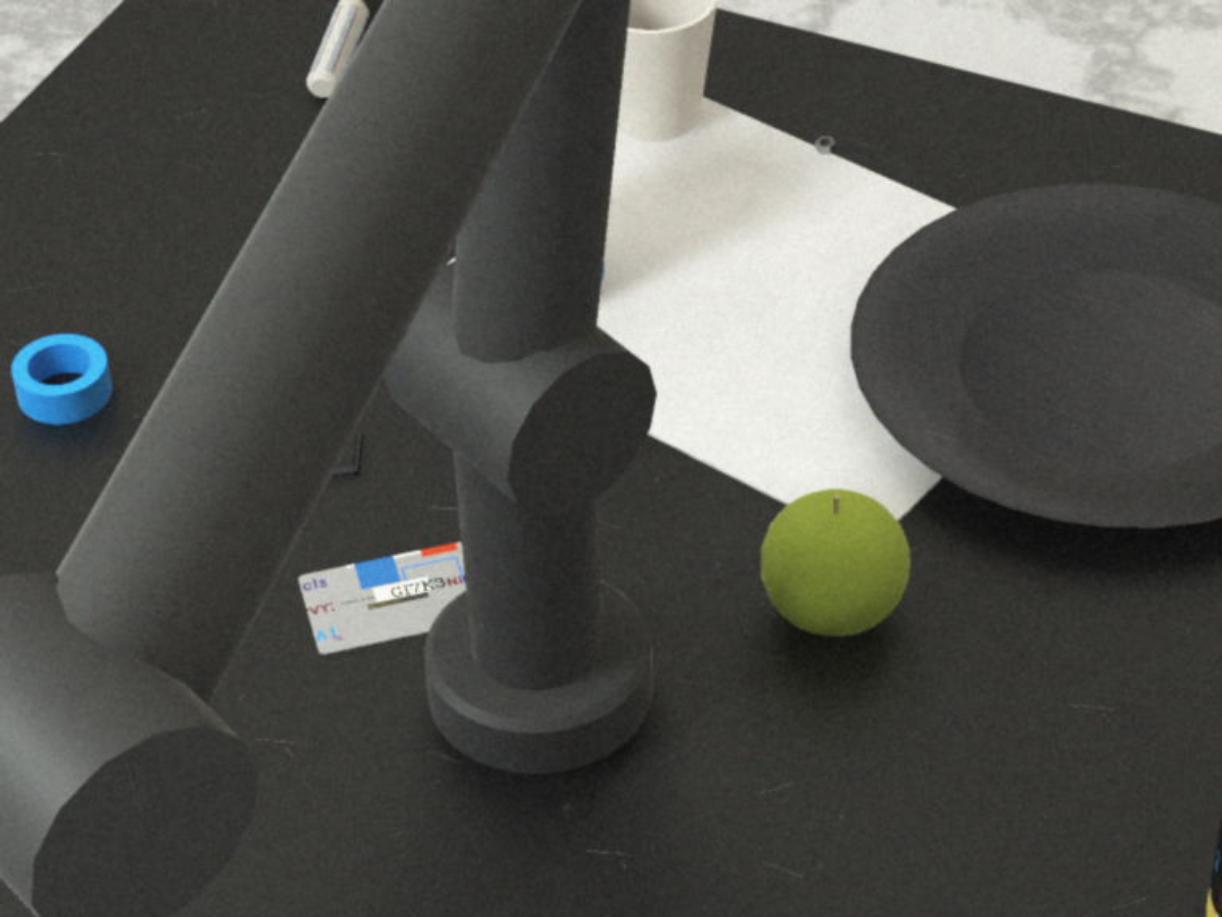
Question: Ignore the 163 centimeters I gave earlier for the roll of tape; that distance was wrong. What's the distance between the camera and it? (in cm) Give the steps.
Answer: Real size ~ 4.5 cm
Opposite edges: (16, 388), (107, 369)
Apparent size = sqrt((107 - 16)**2 + (388 - 369)**2) = 93 px
Focal length ~ 3070 px
Depth = focal length * real size / apparent size = 3070 * 4.5 / 93 = 148.5 cm
